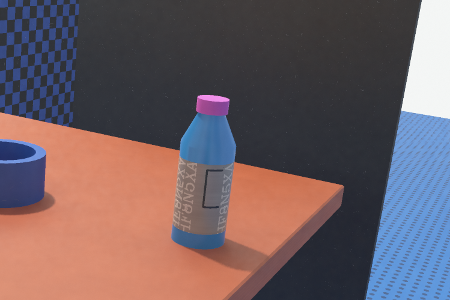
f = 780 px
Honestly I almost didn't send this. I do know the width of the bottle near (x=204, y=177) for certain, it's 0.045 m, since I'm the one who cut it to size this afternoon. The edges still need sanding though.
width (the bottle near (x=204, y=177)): 0.045 m
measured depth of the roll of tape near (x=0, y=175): 0.7 m
